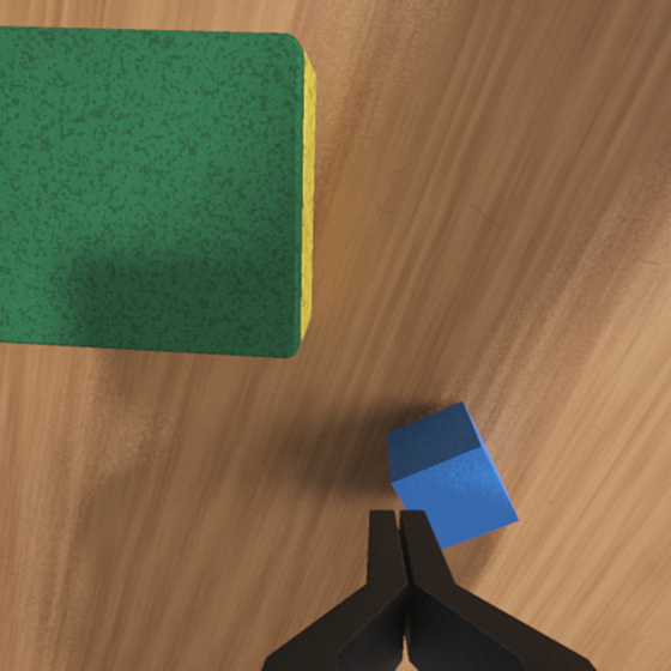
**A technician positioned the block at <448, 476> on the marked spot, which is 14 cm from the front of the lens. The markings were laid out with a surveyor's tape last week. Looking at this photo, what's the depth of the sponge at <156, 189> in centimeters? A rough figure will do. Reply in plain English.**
11 cm from the camera.

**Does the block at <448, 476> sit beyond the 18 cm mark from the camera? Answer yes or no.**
no

